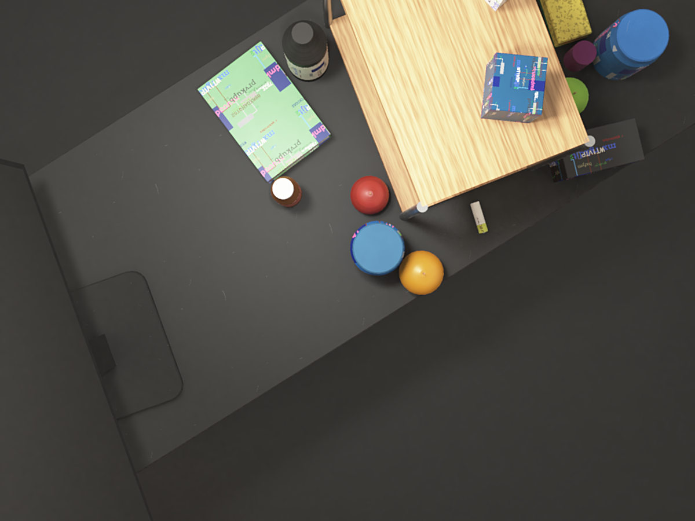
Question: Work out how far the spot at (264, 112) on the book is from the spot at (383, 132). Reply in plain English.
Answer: They're about 18.9 centimetres apart.

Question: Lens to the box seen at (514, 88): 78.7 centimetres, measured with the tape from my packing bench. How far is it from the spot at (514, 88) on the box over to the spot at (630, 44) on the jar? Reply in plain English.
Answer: It comes to 34.3 centimetres.

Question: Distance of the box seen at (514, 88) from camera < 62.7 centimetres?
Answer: nope

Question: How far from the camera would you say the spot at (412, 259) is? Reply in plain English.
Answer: 107.8 centimetres from the camera.

